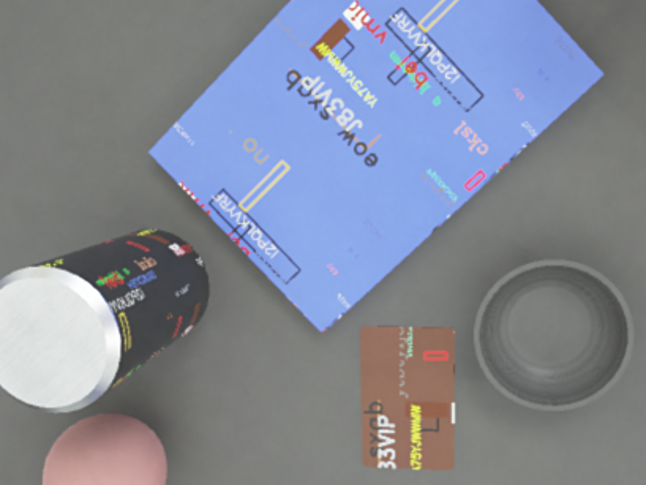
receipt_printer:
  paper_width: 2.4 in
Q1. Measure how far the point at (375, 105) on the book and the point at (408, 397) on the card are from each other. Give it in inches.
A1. Around 6.6 in

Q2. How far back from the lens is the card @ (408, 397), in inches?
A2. Around 17.1 in

